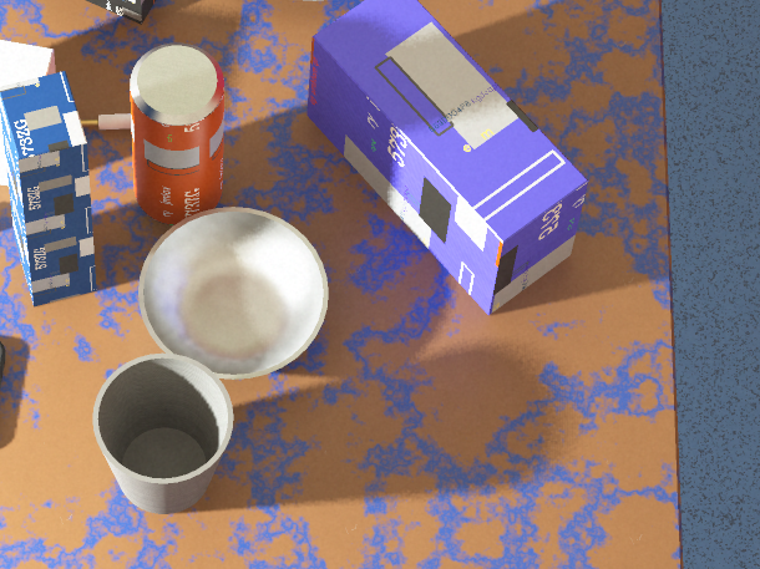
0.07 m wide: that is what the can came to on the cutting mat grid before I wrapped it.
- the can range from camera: 2.36 m.
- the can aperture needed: 0.07 m.
